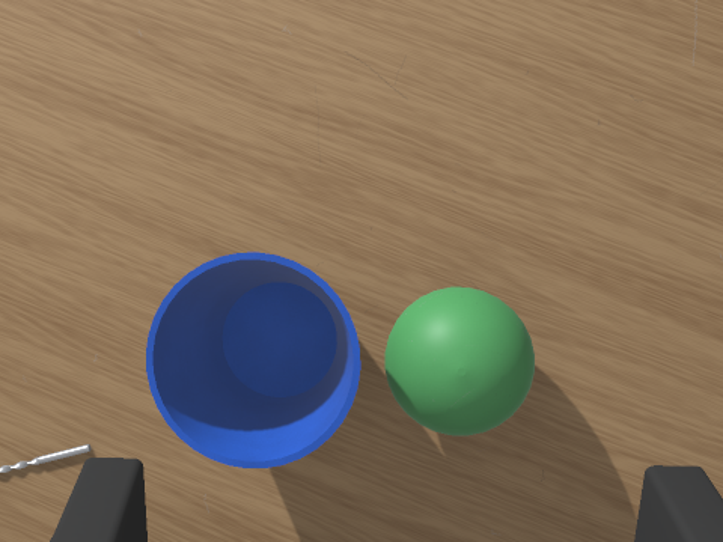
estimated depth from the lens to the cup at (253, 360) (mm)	477
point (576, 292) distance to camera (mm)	469
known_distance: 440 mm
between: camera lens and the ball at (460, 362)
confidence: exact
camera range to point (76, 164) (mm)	520
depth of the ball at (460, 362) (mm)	440
